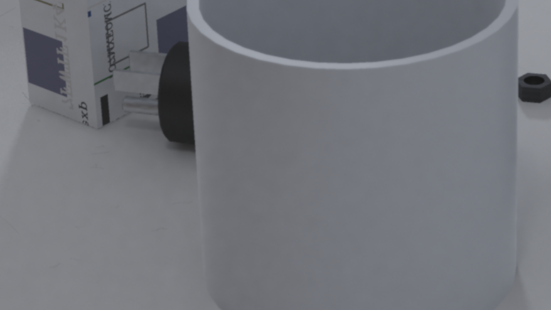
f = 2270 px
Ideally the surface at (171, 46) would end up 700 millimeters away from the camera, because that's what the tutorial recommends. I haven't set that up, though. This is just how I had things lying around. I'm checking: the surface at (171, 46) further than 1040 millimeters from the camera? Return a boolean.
False

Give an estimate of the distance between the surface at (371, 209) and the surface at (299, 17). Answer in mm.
79

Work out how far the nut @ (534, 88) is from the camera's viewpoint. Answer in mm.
672

